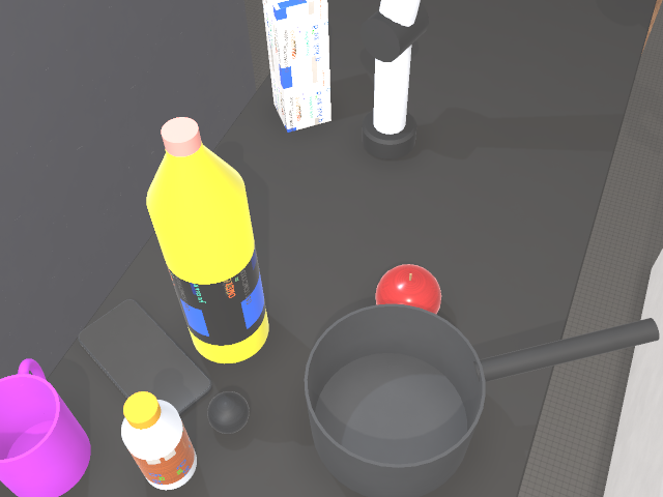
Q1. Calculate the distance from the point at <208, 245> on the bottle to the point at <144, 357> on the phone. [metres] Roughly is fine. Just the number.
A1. 0.23

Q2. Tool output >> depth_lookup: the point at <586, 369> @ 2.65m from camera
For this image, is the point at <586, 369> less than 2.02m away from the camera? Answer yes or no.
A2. No

